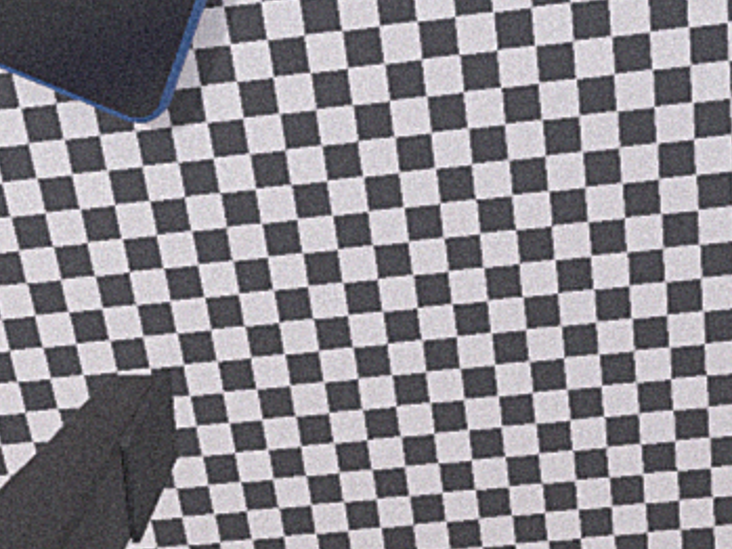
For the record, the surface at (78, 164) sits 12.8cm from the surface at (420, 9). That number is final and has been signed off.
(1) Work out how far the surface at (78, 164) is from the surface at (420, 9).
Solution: The 3D distance between the surface at (78, 164) and the surface at (420, 9) comes to 12.8cm.
